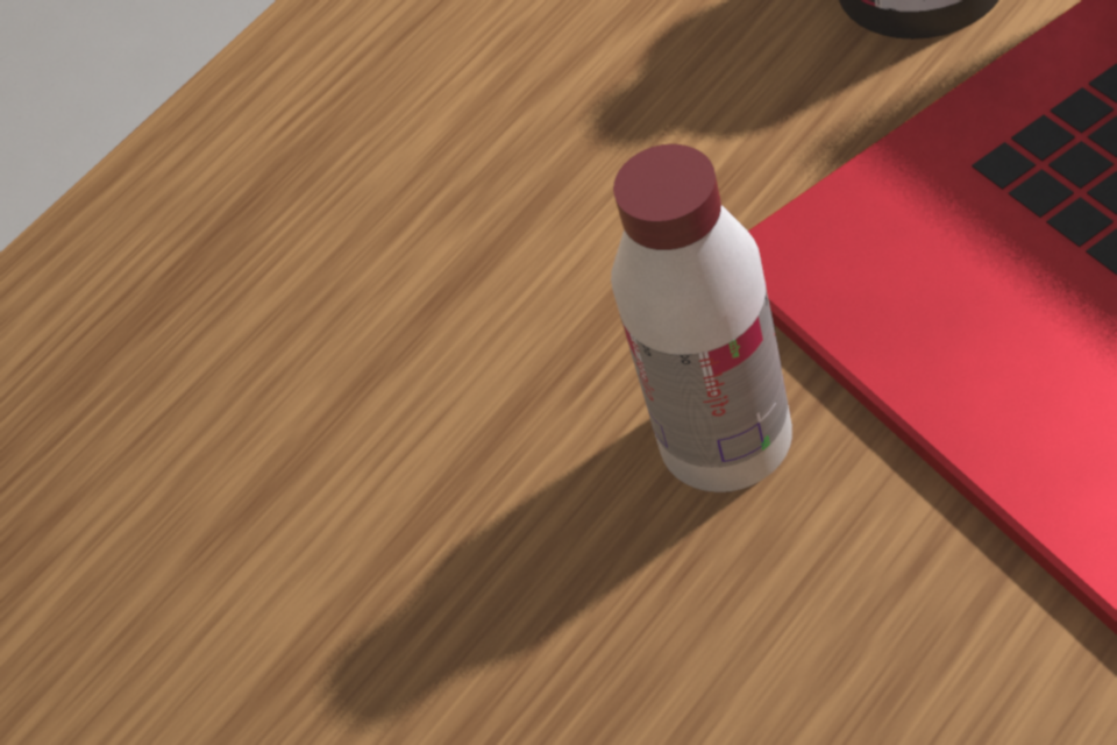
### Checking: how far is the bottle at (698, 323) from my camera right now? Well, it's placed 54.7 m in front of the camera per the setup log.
54.7 m can't be right. It looks like about 54.7 centimeters.

